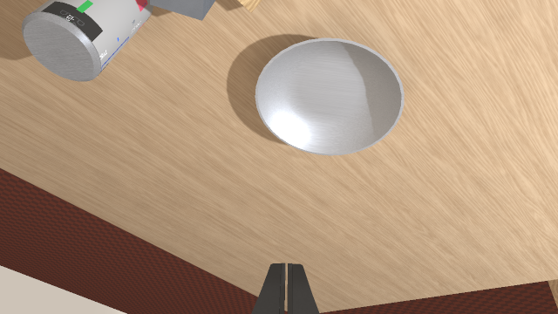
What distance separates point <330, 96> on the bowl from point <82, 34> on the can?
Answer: Just about 27 centimeters.
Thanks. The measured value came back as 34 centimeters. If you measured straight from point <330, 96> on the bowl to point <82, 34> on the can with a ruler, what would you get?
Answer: The answer is 34 centimeters.
